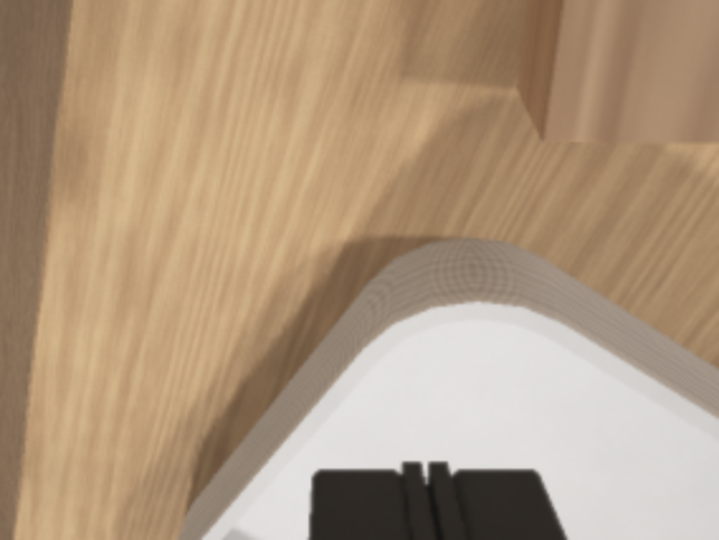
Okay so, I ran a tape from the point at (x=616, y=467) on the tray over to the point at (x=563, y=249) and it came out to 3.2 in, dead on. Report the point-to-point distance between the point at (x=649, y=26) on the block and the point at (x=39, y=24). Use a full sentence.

As the crow flies, the point at (x=649, y=26) on the block to the point at (x=39, y=24) is 38.9 in.

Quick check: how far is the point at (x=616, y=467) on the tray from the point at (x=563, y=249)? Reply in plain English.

Straight-line distance, the point at (x=616, y=467) on the tray to the point at (x=563, y=249): 3.2 in.

